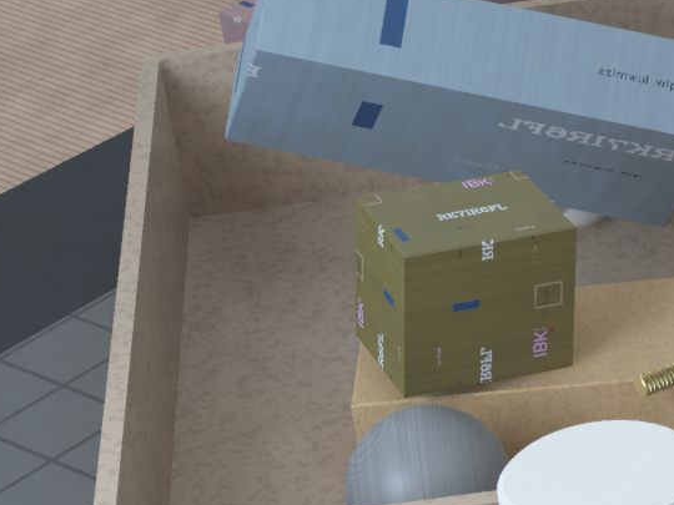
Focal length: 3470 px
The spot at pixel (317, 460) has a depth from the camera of 124 cm.
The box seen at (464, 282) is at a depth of 117 cm.
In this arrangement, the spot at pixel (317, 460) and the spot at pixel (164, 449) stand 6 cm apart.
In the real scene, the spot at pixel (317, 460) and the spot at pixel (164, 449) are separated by 6 cm, point to point.
